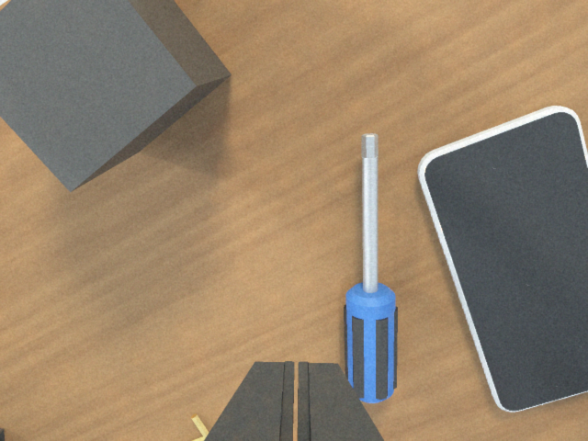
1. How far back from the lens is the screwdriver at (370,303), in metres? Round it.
roughly 0.24 m
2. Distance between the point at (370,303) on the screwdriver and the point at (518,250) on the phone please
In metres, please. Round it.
roughly 0.08 m
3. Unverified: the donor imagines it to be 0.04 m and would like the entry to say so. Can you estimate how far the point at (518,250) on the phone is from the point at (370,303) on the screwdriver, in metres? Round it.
roughly 0.08 m
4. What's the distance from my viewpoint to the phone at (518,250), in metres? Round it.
roughly 0.25 m
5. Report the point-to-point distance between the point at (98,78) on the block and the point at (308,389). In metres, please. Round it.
roughly 0.13 m
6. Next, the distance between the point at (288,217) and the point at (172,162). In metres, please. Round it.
roughly 0.06 m
